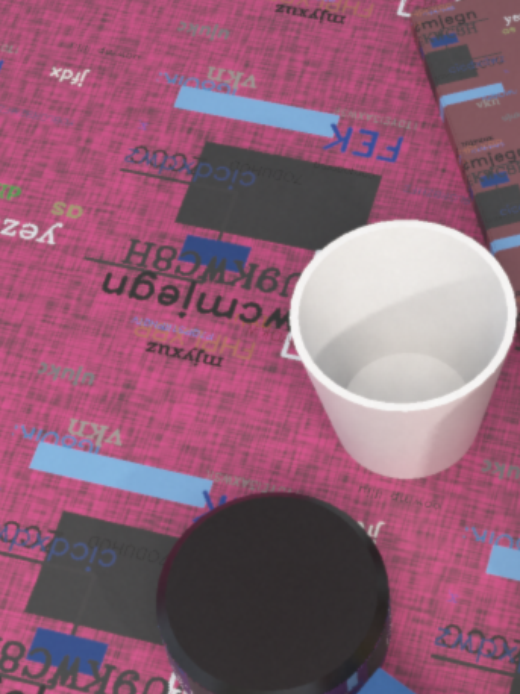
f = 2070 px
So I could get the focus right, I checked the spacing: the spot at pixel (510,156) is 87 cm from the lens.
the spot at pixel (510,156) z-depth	87 cm
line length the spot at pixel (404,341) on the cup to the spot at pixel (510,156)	10.1 cm
